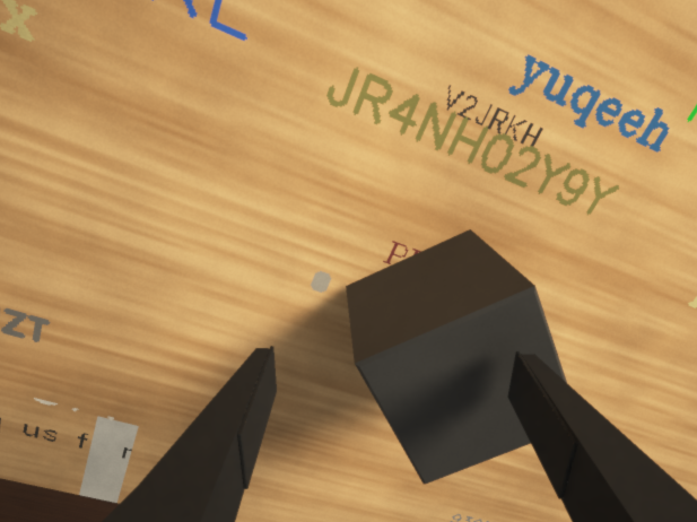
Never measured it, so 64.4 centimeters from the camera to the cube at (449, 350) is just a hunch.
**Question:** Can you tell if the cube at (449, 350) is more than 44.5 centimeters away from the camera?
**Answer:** No.

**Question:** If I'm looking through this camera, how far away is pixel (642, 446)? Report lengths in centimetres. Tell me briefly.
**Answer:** Approximately 21 centimeters.

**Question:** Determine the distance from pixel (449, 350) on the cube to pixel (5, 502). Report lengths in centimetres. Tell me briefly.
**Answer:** It comes to 183.7 centimeters.

